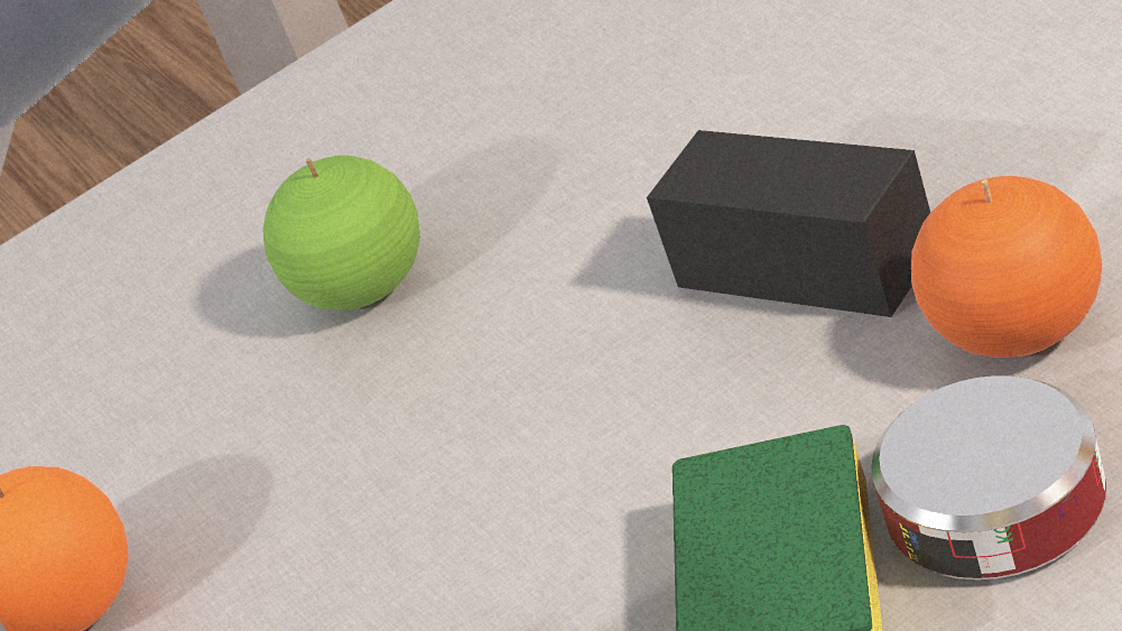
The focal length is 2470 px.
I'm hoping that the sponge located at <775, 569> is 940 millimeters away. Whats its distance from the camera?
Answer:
946 millimeters
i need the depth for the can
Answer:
936 millimeters
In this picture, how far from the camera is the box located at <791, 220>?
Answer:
1068 millimeters
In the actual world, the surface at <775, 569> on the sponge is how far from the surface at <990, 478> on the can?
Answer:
88 millimeters
